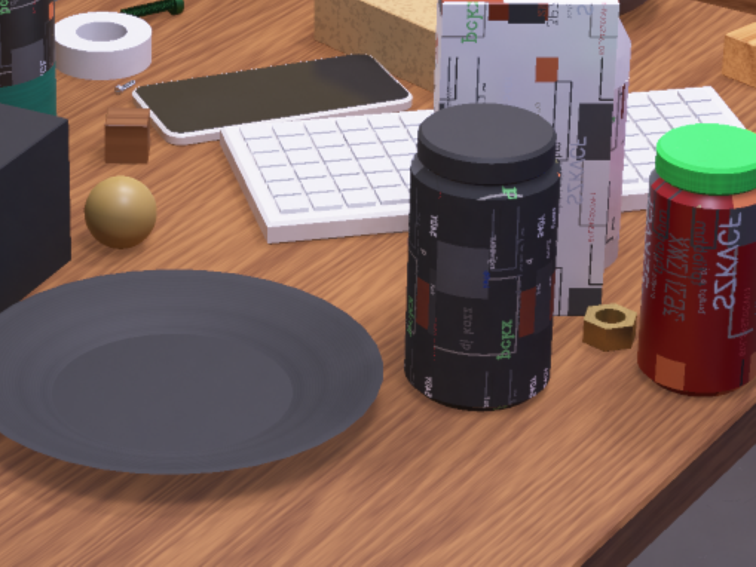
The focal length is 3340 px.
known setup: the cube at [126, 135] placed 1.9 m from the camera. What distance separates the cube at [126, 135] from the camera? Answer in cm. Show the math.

Depth = 190.0 cm (given)
There's nothing to calculate: the depth is 190.0 cm.
